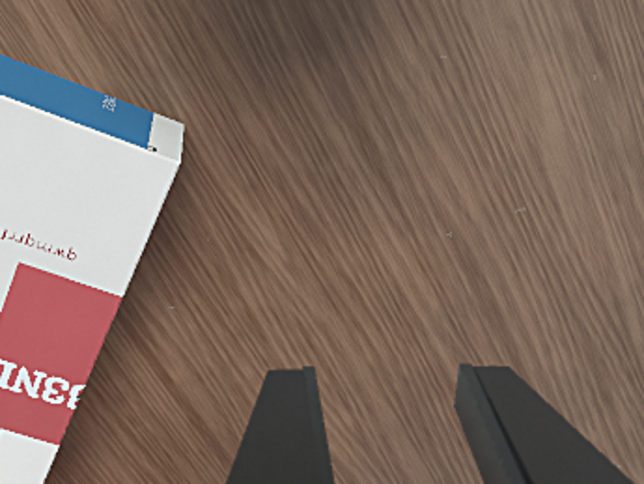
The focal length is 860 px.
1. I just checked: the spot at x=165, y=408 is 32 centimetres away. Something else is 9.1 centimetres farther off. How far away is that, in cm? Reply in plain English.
That would be 41.1 centimetres.
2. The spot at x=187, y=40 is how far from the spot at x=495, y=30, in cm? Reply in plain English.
The 3D distance between the spot at x=495, y=30 and the spot at x=187, y=40 comes to 9.2 centimetres.
